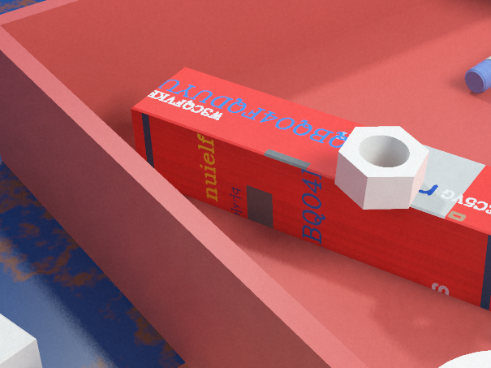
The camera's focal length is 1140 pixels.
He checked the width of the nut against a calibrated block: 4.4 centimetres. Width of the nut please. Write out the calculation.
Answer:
Physical span ≈ 4.4 cm (as stated)
So the width is 4.4 cm.
